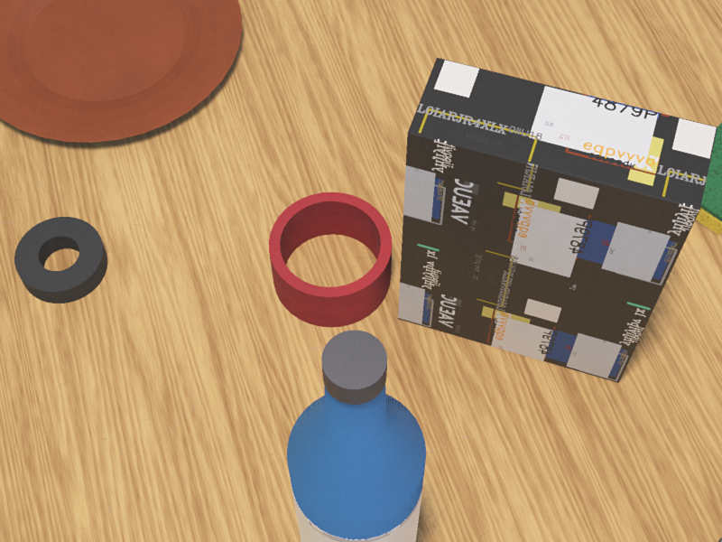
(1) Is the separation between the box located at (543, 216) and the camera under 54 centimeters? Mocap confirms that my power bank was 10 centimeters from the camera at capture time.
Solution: No
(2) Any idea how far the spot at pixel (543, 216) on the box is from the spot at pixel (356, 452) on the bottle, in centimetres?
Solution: 20.9 centimeters
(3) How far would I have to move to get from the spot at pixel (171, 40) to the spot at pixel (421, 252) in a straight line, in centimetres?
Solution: 37.1 centimeters
